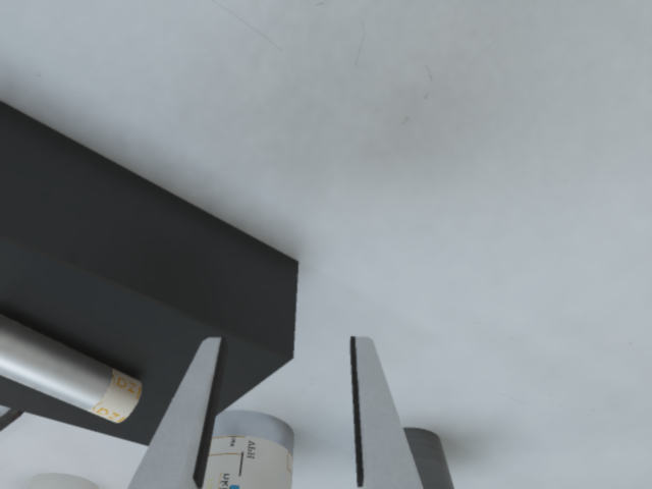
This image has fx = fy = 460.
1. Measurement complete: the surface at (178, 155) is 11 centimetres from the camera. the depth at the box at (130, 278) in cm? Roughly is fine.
roughly 9 centimetres
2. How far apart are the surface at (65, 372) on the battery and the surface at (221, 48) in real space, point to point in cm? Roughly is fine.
roughly 8 centimetres
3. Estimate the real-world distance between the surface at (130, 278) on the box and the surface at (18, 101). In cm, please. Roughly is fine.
roughly 5 centimetres
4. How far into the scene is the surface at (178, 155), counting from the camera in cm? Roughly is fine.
11 centimetres
